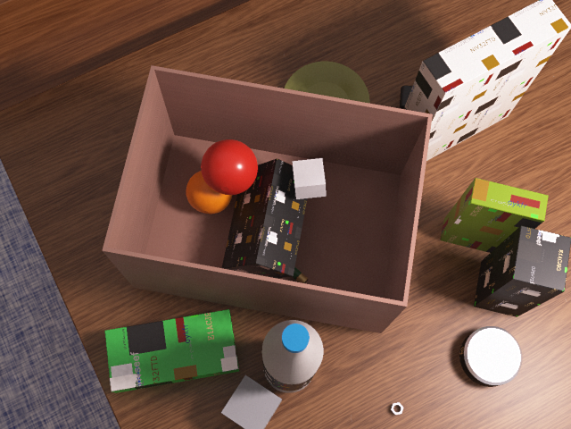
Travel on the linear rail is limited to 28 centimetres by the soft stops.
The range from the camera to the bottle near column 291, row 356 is 85 centimetres.
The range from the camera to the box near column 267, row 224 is 104 centimetres.
